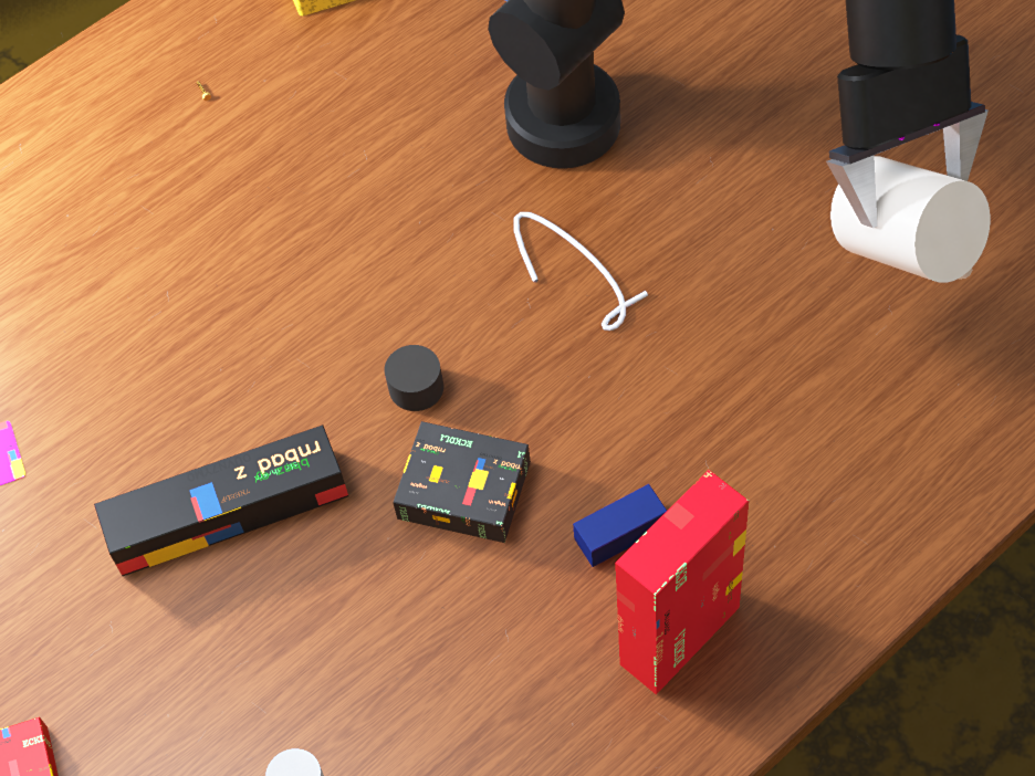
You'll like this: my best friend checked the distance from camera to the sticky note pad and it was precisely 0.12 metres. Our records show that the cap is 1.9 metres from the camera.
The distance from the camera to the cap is 1.9 metres.
